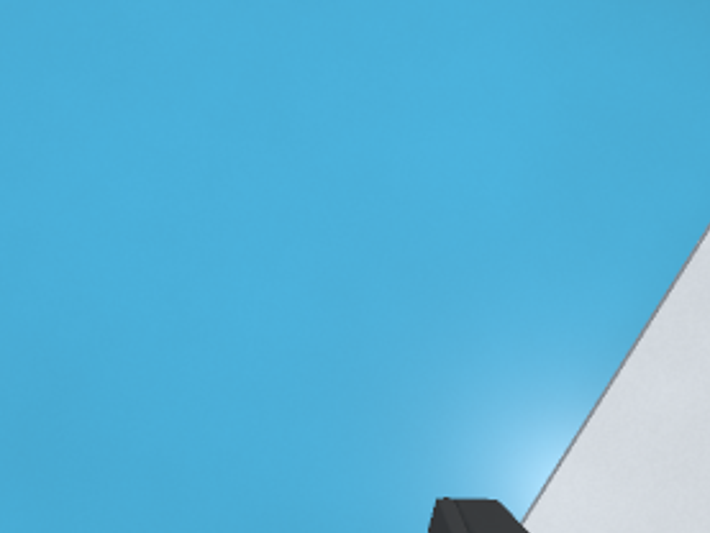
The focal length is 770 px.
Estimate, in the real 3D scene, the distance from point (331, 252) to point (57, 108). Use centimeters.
~5.4 cm

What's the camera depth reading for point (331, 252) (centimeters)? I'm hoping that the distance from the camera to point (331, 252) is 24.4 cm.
~14 cm

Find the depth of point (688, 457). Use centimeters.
~16 cm

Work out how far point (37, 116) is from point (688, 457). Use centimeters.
~13.3 cm

